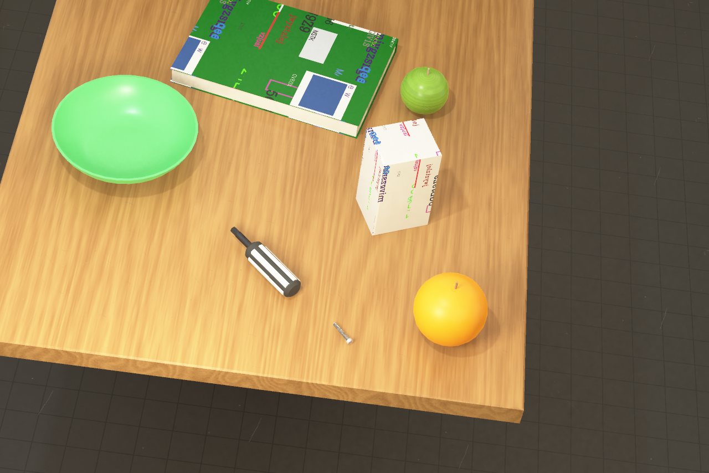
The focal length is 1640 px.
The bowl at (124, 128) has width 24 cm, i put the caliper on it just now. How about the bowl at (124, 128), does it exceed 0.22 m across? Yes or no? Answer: Yes.
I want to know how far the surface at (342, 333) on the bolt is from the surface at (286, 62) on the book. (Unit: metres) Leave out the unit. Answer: 0.58
